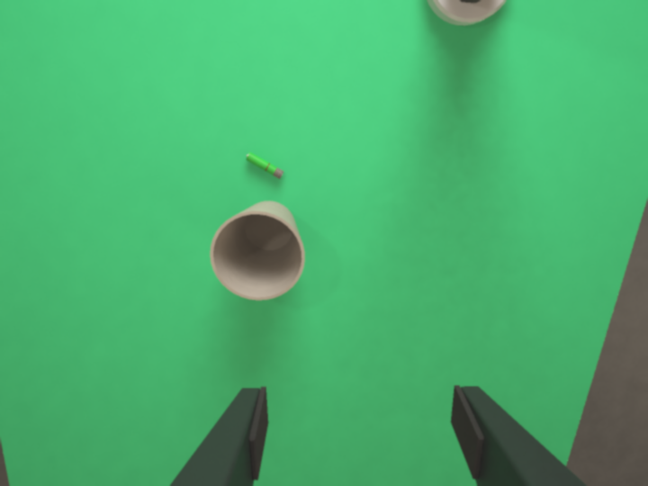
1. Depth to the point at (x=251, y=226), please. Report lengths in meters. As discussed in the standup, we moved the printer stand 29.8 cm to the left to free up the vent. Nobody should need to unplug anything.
0.51 m
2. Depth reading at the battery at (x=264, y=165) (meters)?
0.482 m
